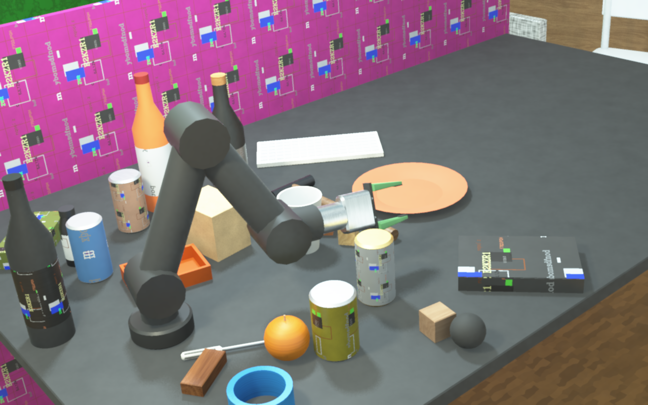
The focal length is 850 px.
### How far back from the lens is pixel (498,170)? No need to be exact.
1.9 metres.

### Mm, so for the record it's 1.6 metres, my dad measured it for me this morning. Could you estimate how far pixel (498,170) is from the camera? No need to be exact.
1.6 metres.

